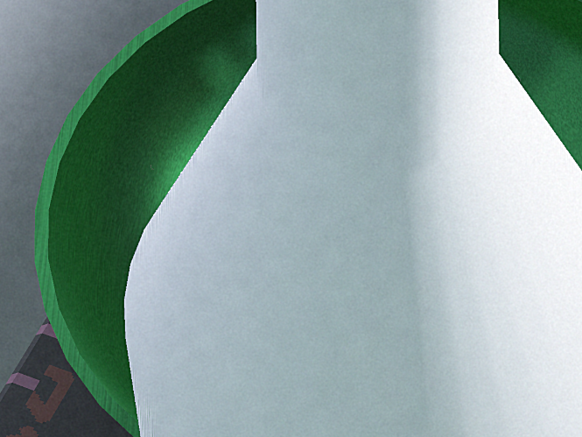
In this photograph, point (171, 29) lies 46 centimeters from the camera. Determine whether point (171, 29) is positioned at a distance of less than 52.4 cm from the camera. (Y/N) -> Y
